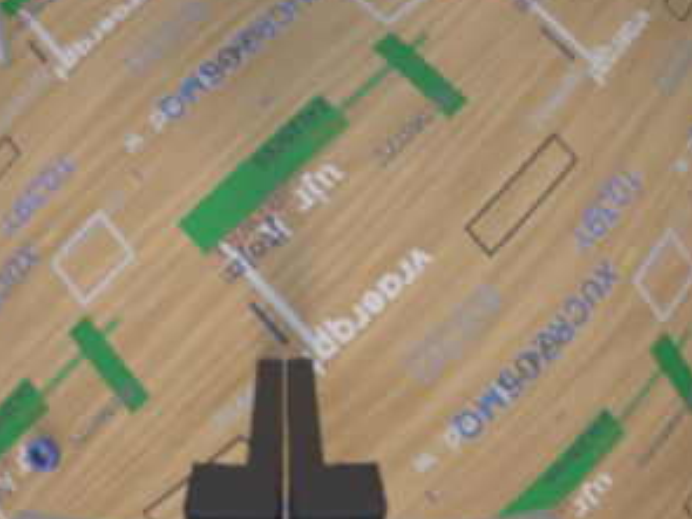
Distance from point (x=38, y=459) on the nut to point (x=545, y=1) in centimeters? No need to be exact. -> The 3D distance between point (x=38, y=459) on the nut and point (x=545, y=1) comes to 28 centimetres.
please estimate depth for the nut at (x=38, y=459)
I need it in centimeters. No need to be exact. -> The depth of the nut at (x=38, y=459) is 15 centimetres.
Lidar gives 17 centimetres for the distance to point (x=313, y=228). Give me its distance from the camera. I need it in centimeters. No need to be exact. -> Measured from the camera, point (x=313, y=228) is 17 centimetres away.
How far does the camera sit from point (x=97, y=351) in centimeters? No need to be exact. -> The distance between the lens and point (x=97, y=351) is 16 centimetres.
